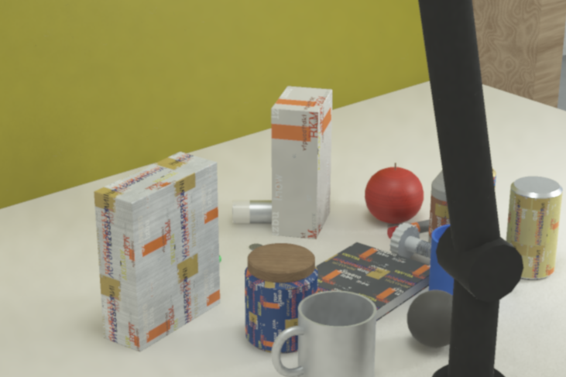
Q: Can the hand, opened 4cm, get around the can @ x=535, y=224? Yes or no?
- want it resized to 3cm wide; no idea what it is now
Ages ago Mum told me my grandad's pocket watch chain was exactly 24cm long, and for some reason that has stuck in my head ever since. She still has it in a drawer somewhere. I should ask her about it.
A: no
